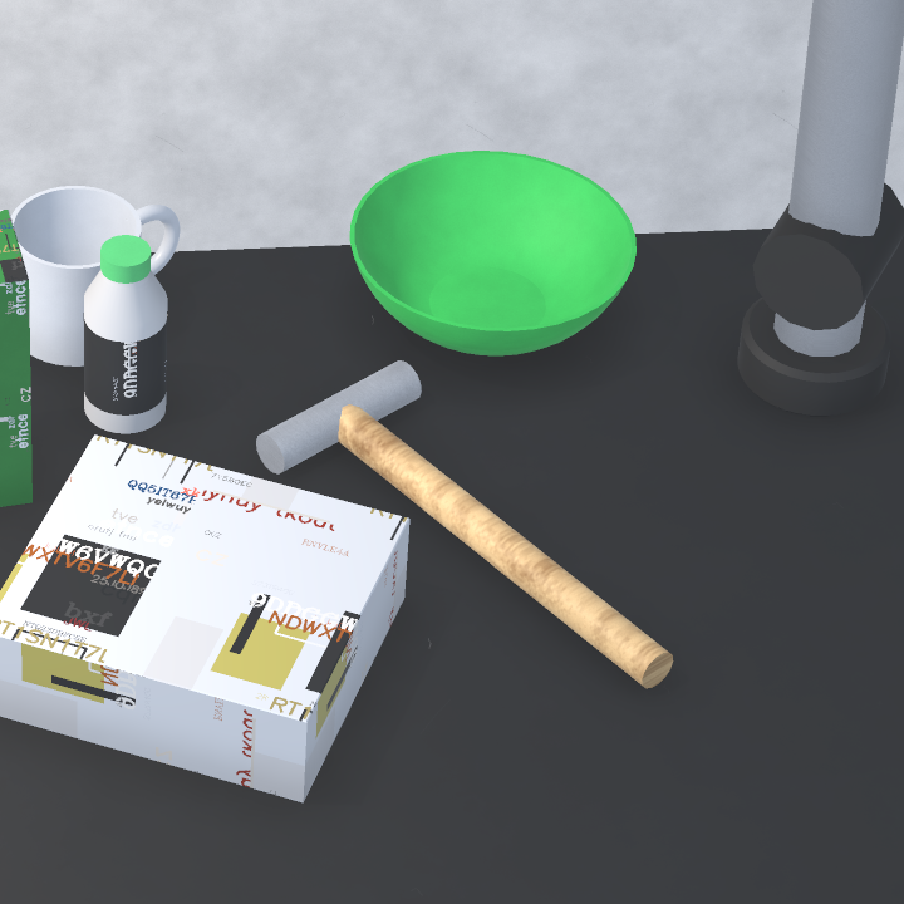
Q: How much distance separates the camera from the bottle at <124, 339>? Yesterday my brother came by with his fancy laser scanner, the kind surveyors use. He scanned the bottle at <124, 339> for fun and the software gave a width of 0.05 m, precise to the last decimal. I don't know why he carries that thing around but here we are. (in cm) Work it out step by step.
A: Physical span = 5.0 cm (as stated)
Endpoints: (84, 333), (166, 333)
Span in pixels = 166 - 84 = 82 px
Focal length ≈ 4050 px
Depth = focal length * physical span / span in pixels = 4050 * 5.0 / 82 = 247.0 cm
